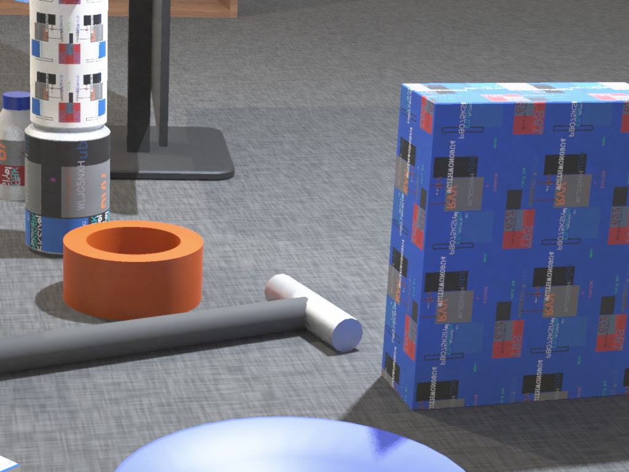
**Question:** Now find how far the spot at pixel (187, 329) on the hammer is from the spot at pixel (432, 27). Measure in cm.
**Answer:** It's about 173cm.

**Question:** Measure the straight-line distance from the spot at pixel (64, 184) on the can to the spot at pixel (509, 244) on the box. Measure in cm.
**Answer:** roughly 44cm

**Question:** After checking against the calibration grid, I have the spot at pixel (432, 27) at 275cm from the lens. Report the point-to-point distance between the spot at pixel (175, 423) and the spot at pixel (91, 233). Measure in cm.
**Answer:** Straight line: 28cm.

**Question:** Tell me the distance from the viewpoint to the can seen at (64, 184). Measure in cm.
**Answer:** That's 126cm.

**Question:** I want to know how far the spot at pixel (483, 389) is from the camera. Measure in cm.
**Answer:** Depth: 100cm.

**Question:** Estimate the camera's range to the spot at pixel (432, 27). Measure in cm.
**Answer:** You said it's 275cm.

